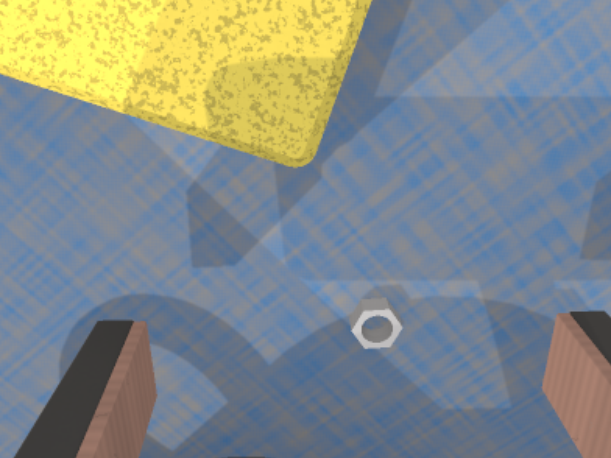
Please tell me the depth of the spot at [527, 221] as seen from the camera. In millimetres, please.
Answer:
119 millimeters
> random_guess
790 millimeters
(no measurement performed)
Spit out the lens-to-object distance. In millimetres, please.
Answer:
119 millimeters
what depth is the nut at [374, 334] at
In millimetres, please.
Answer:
127 millimeters
